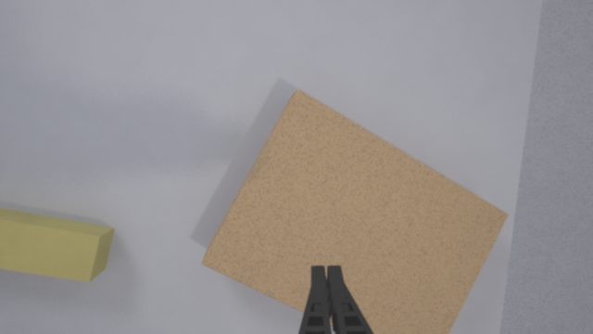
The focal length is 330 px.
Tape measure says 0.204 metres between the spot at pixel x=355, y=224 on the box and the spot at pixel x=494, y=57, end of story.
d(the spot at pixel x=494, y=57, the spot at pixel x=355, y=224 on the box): 0.204 metres
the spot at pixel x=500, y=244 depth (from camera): 0.305 metres
